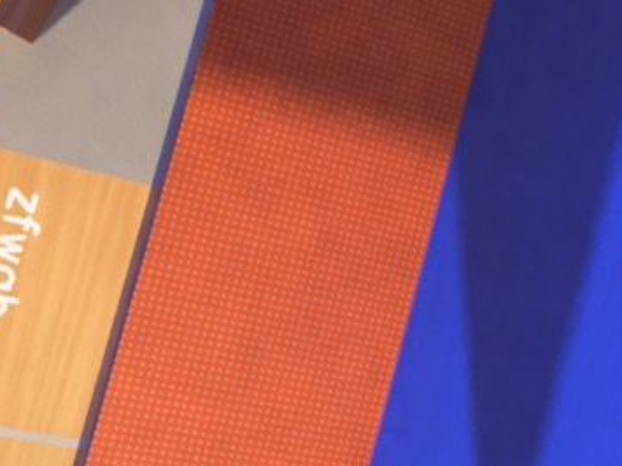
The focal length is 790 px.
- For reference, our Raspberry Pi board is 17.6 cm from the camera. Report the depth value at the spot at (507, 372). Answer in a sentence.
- I'd estimate 69.1 cm.
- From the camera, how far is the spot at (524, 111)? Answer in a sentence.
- Its depth is about 79.4 cm.
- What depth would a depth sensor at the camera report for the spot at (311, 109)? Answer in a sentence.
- It's 99.2 cm away.
